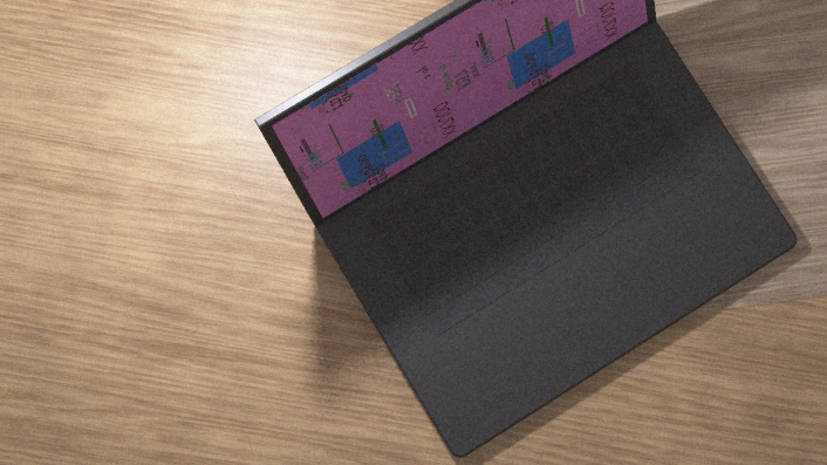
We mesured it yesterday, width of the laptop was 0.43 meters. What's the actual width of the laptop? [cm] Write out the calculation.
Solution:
Actual span = 43.0 cm, as given
No estimate is needed, so the answer is 43.0 cm.
